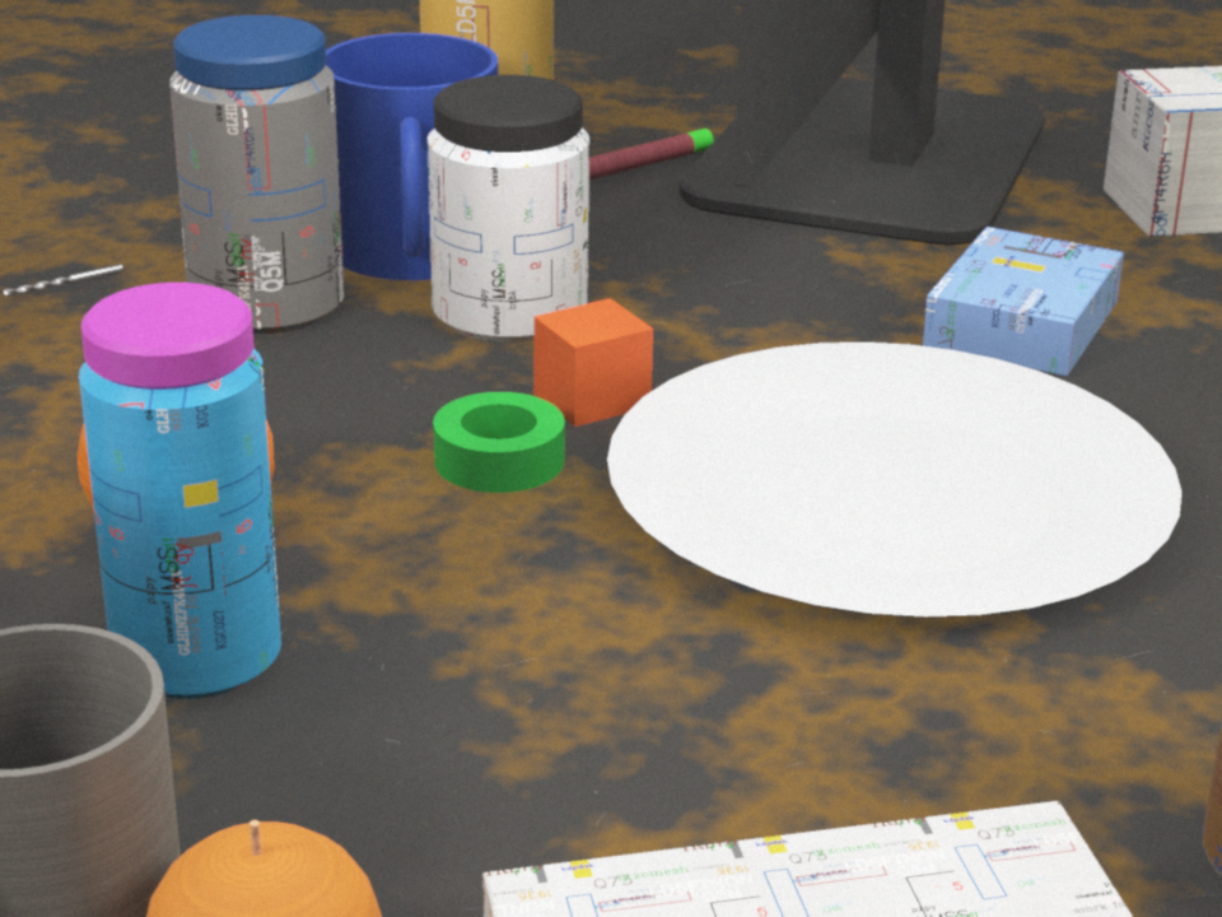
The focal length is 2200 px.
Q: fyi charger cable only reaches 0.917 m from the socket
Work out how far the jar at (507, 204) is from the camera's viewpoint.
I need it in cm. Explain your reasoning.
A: Actual size ≈ 12.4 cm
Edge pixels: (508, 75), (508, 341)
Size in the image = 341 - 75 = 266 px
Distance from the camera = focal length * actual size / size in the image = 2200 * 12.4 / 266 = 102.6 cm
